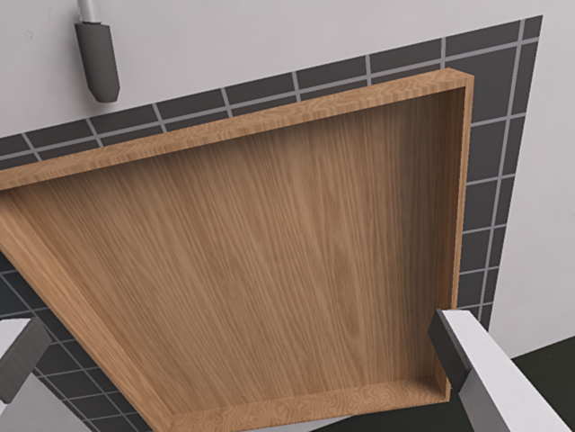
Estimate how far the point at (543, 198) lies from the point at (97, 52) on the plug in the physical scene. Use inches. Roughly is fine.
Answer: 12 inches
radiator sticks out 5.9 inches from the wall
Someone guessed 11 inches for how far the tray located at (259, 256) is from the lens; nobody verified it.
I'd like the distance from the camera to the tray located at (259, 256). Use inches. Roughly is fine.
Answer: 10 inches
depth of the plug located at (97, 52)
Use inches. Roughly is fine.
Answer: 7 inches
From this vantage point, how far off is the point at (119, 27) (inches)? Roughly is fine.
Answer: 7 inches
